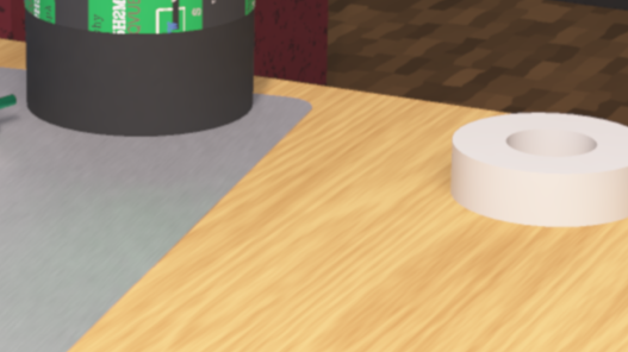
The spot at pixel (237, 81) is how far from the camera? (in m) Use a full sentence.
The depth of the spot at pixel (237, 81) is 1.046 m.
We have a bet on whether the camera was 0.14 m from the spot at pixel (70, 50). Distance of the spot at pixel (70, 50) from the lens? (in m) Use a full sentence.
Seen from the camera, the spot at pixel (70, 50) lies at a depth of 1.026 m.
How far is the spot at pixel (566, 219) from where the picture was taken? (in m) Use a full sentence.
The distance between the lens and the spot at pixel (566, 219) is 0.946 m.
